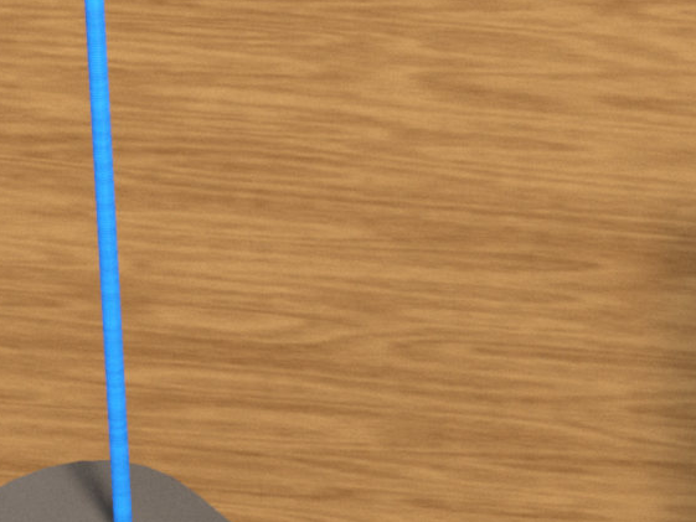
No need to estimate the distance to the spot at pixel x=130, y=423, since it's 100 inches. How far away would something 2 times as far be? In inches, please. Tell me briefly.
That comes to 200 inches.

